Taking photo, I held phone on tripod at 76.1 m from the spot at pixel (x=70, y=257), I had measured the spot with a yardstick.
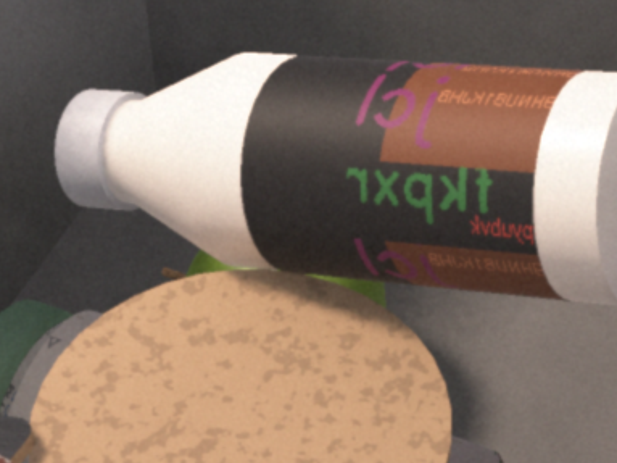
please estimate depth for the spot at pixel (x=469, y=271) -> Approx. 56 cm
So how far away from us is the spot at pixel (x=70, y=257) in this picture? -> I think there's been a mix-up: it looks like 76.1 cm, not 76.1 m.
